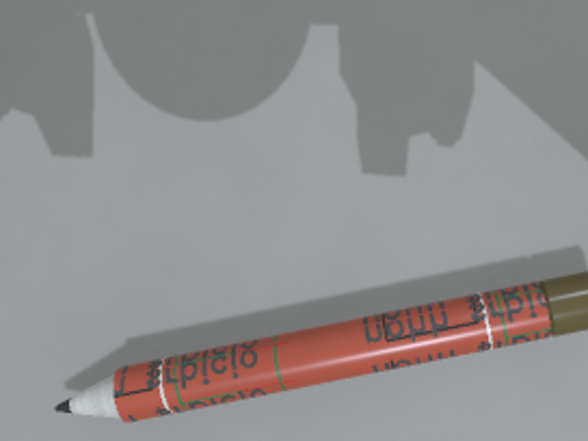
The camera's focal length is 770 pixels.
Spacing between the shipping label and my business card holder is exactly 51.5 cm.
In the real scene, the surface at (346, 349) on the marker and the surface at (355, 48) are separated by 8.4 cm, point to point.
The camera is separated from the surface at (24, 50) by 23.2 cm.
